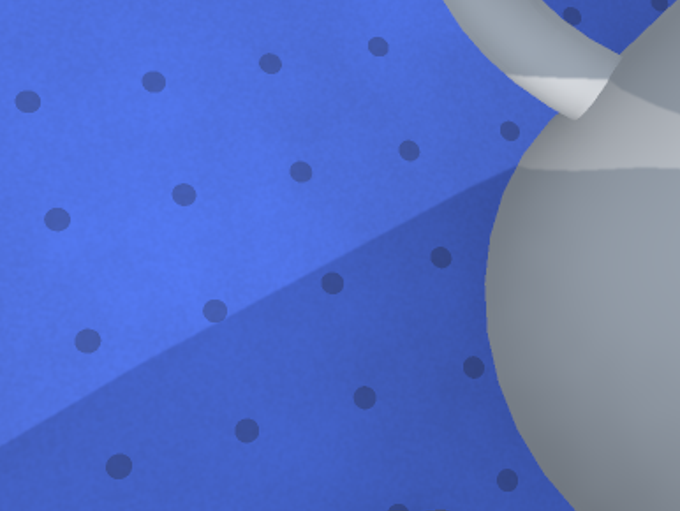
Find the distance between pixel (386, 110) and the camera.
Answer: 13.7cm.
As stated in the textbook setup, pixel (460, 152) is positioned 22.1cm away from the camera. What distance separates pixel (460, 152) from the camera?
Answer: 22.1cm.
